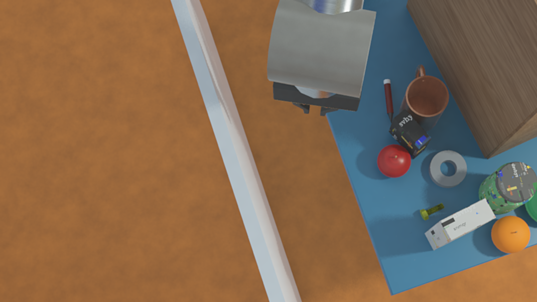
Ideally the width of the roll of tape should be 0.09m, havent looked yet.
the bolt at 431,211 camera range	1.31m.
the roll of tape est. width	0.07m.
